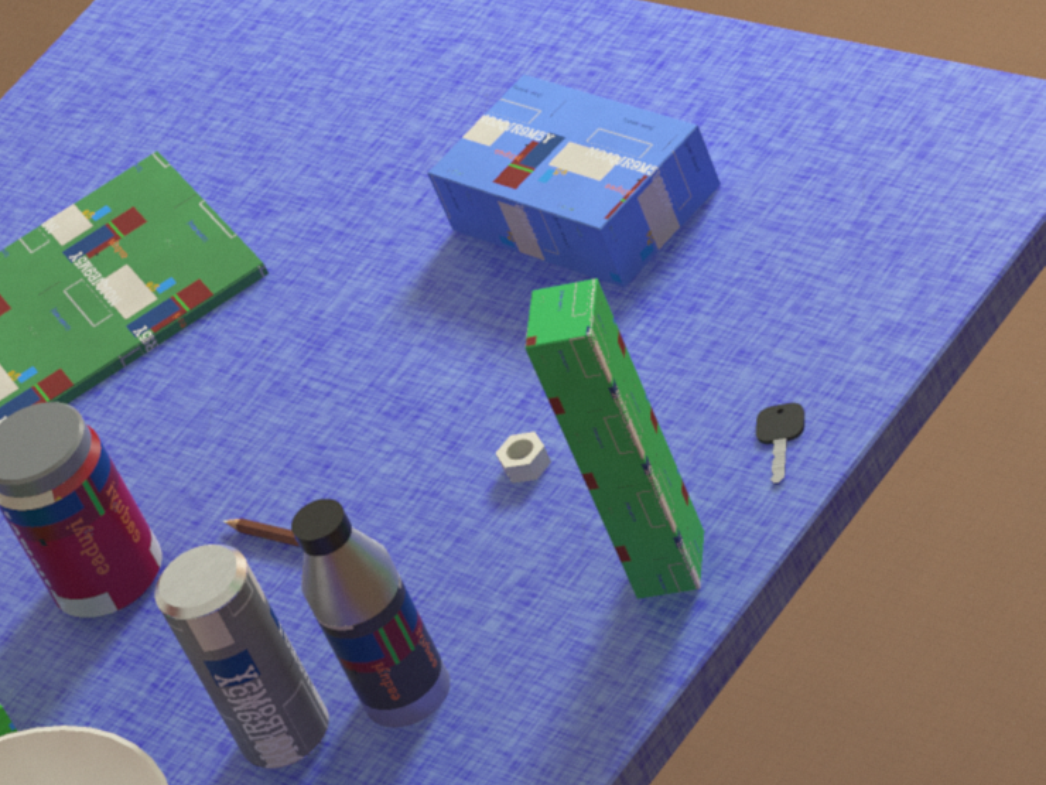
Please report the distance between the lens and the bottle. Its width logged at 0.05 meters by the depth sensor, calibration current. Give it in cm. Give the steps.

Actual size: about 5.0 cm, as given
Opposite edges: (324, 632), (406, 591)
Size in the image = sqrt((406 - 324)^2 + (632 - 591)^2) = 92 px
Focal length: about 3870 px
Distance from the camera = focal length * actual size / size in the image = 3870 * 5.0 / 92 = 210.3 cm
